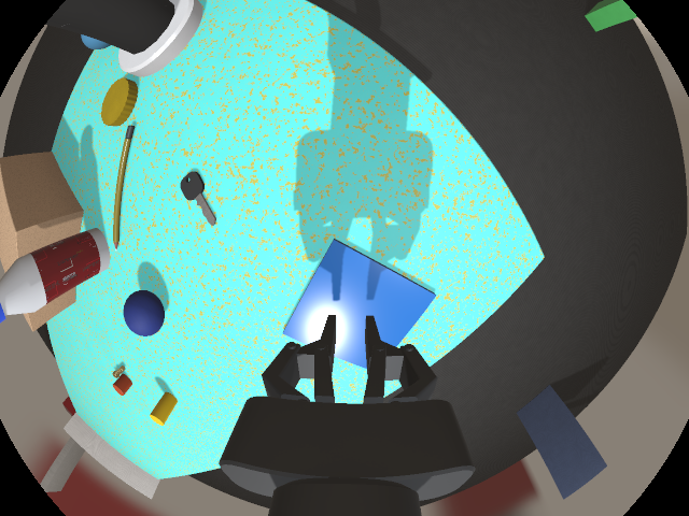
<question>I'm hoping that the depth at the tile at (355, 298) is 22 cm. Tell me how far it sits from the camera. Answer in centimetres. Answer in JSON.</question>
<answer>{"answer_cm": 17}</answer>
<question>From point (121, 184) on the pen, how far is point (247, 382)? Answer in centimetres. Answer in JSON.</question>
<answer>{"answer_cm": 23}</answer>
